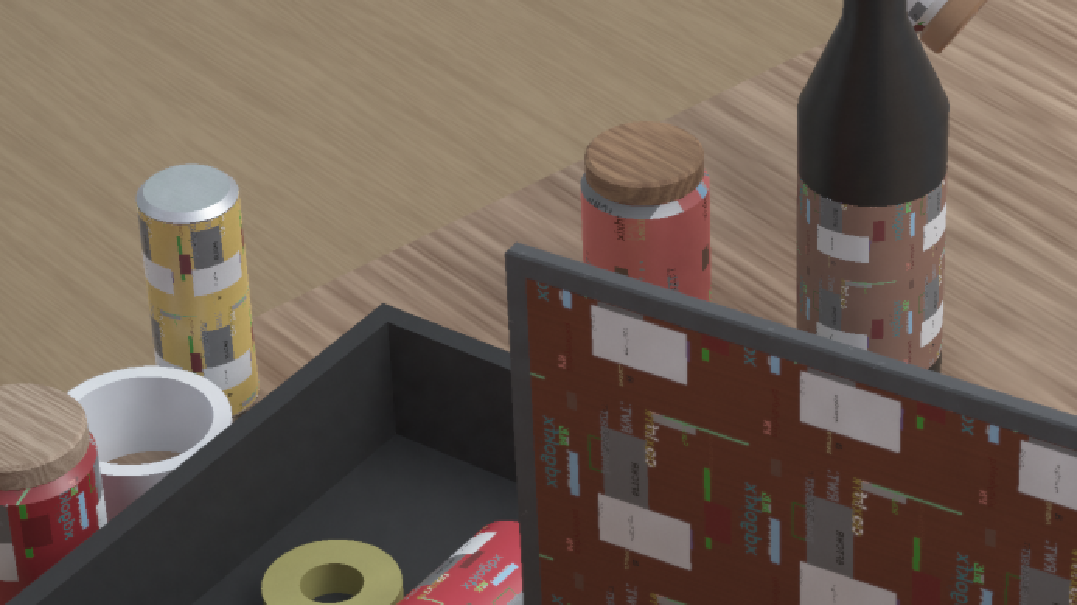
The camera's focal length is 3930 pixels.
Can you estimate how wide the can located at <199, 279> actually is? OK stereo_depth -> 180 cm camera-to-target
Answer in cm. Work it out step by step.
Distance from the camera = 180.0 cm (as stated)
Edge pixels: (148, 297), (247, 286)
Span in the image = √((247 - 148)² + (297 - 286)²) = 100 px
Physical span = distance from the camera × span in the image / focal length = 180.0 × 100 / 3930 = 4.6 cm
